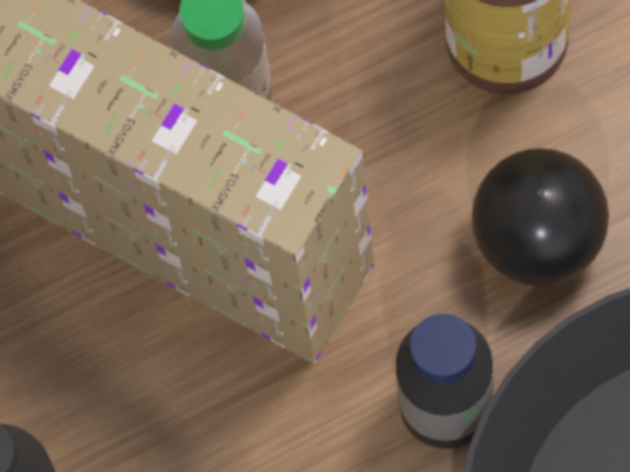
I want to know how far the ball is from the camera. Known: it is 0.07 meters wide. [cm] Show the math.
Physical size ≈ 7.0 cm (your figure)
Endpoints: (491, 265), (588, 168)
Size in pixels = sqrt((588 - 491)^2 + (265 - 168)^2) = 137 px
Focal length ≈ 3330 px
Distance from the camera = focal length * physical size / size in pixels = 3330 * 7.0 / 137 = 170.1 cm
